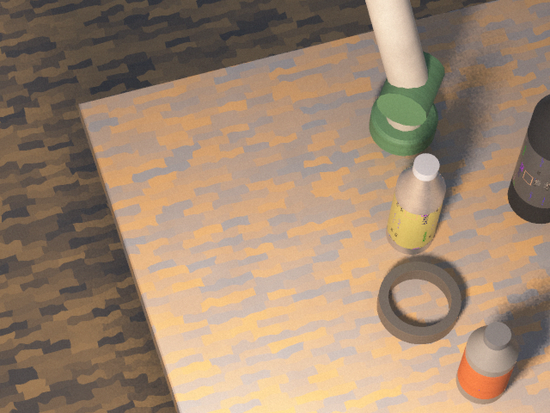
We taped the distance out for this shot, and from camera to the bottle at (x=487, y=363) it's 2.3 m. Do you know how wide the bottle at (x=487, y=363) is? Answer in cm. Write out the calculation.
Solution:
Depth ~ 230.0 cm, as given
Endpoints: (463, 353), (512, 371)
Size in the image = sqrt((512 - 463)**2 + (371 - 353)**2) = 52 px
Focal length ~ 2040 px
True size = depth * size in the image / focal length = 230.0 * 52 / 2040 = 5.9 cm
